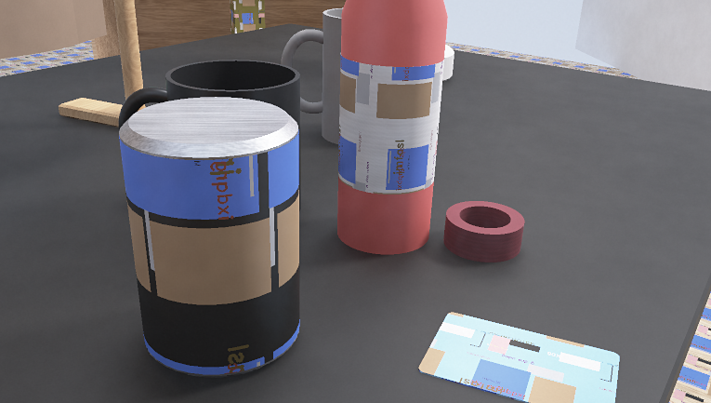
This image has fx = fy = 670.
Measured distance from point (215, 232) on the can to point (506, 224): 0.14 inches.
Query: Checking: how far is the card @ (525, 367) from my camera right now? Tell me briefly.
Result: That's 12.2 inches.
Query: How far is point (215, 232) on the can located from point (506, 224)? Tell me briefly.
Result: Roughly 8.7 inches. The 0.14 inches figure must have the wrong number or unit.
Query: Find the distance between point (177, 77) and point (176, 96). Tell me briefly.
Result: Straight line: 1.5 inches.
